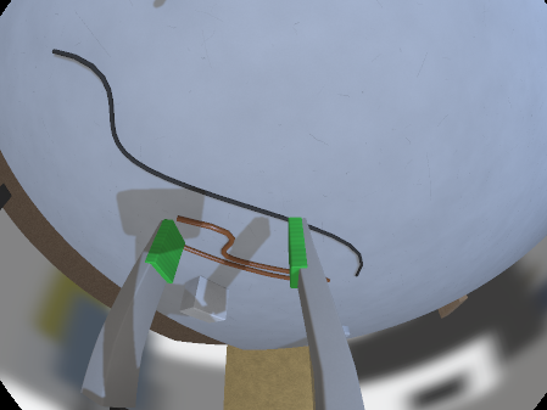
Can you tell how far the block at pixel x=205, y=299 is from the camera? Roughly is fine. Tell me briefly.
Around 0.21 m.
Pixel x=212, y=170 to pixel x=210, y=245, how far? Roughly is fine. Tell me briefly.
Close to 0.08 m.
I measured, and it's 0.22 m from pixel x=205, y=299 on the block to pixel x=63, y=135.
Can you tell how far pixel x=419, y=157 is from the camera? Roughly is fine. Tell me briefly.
0.12 m from the camera.
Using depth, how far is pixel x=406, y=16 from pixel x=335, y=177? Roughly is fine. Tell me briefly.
0.12 m
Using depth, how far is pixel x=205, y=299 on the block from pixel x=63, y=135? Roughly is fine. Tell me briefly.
I get 0.22 m.
